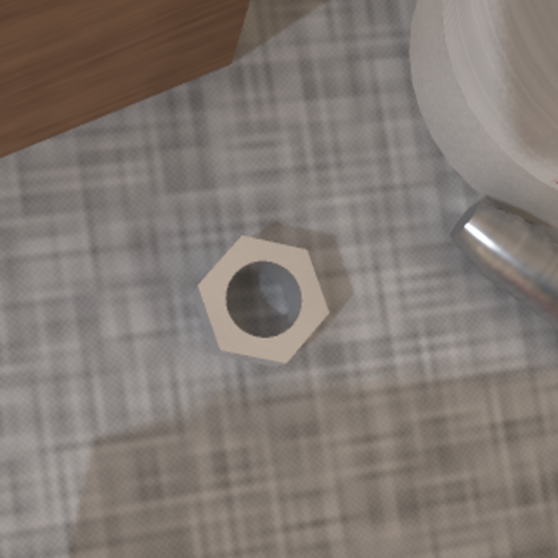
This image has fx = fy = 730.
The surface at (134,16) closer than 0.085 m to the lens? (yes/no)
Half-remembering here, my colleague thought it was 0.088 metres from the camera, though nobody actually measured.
No

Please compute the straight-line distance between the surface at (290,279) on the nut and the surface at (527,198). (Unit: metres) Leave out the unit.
0.045

